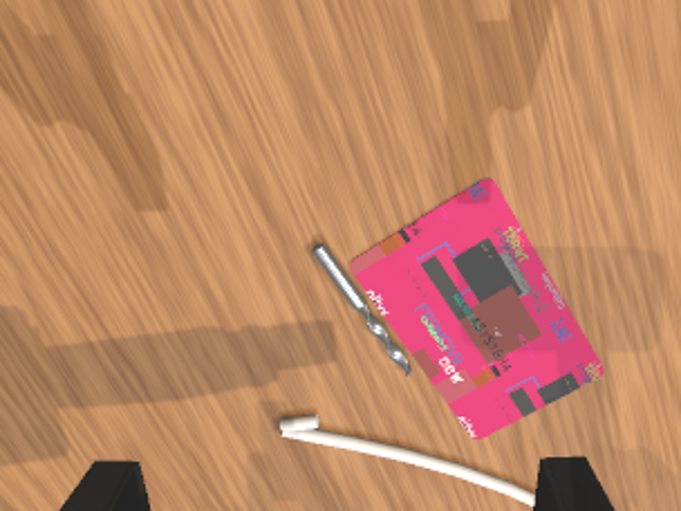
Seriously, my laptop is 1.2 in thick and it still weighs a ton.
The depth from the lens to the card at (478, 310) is 7 in.
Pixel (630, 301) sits 7 in from the camera.
